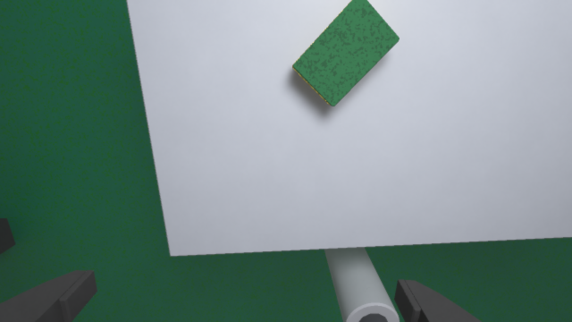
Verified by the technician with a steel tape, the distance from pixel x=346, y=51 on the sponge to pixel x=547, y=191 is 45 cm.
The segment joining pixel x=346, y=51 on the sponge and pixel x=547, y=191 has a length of 45 cm.
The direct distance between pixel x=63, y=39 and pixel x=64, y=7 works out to 13 cm.
